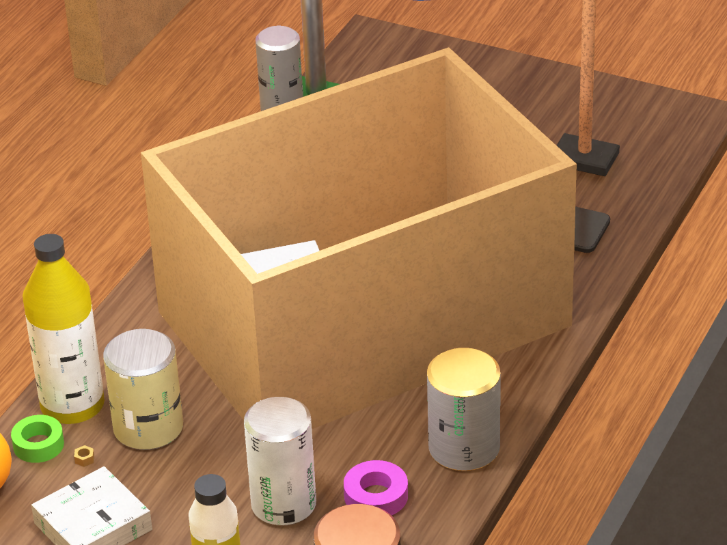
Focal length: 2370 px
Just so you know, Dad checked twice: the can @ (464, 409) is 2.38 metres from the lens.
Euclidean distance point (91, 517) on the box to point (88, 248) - 1.79 metres.
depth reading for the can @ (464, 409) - 2.38 metres.
